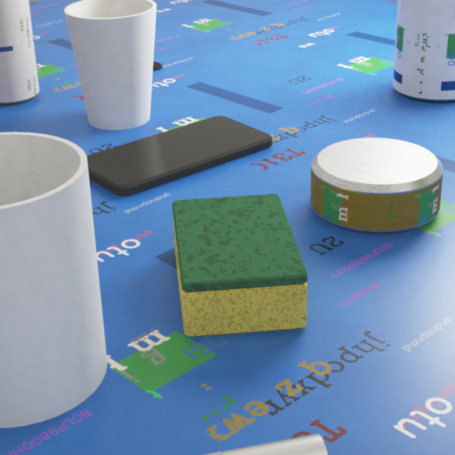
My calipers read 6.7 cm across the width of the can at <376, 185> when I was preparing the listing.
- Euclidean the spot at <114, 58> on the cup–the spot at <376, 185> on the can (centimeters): 21.3
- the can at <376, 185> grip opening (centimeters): 6.7
